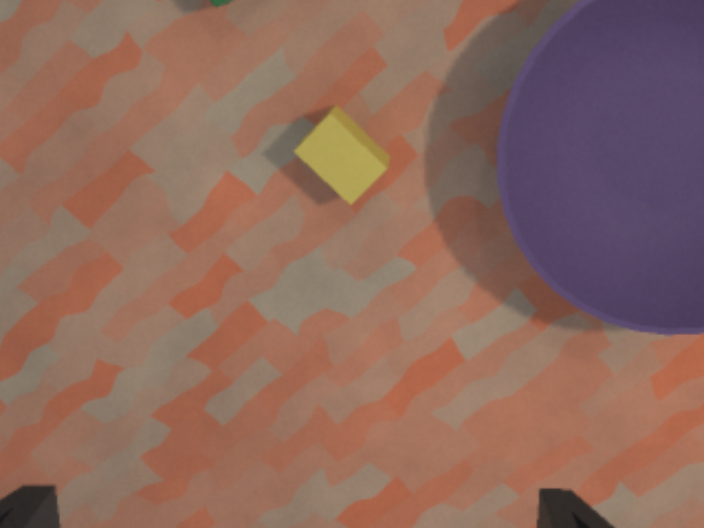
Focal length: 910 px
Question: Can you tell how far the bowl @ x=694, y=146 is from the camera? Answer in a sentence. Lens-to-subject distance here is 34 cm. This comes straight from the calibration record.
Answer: The camera sees the bowl @ x=694, y=146 at a depth of 34 cm.

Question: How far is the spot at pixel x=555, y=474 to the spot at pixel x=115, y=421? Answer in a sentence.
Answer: The direct distance between the spot at pixel x=555, y=474 and the spot at pixel x=115, y=421 works out to 19.4 cm.

